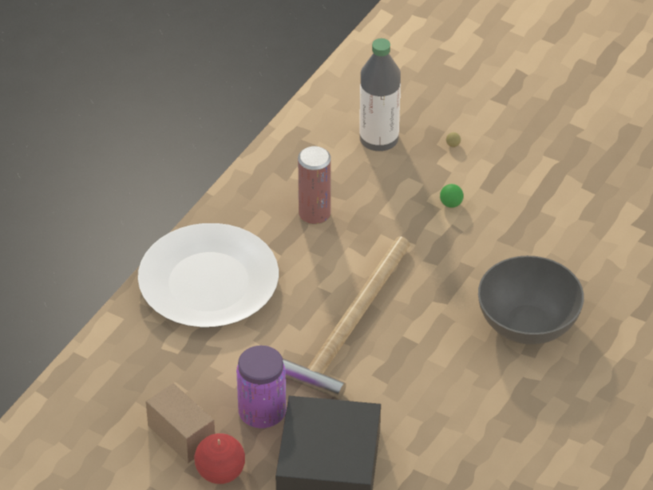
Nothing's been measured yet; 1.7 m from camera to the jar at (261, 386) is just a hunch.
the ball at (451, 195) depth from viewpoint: 3.66 m
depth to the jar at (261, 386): 3.29 m
